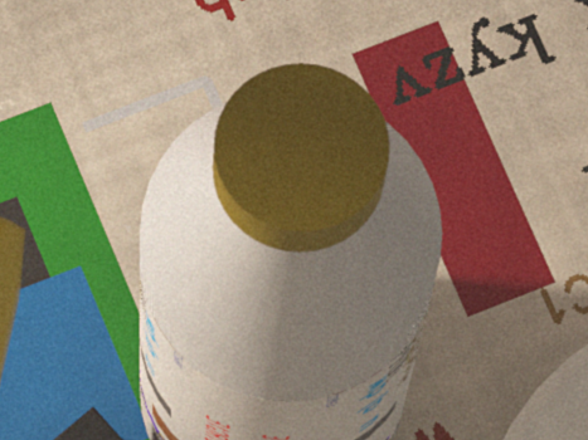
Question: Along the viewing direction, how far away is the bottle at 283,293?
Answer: The depth is 739 mm.

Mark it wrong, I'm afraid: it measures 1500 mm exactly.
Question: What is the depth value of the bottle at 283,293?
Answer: The depth is 1500 mm.

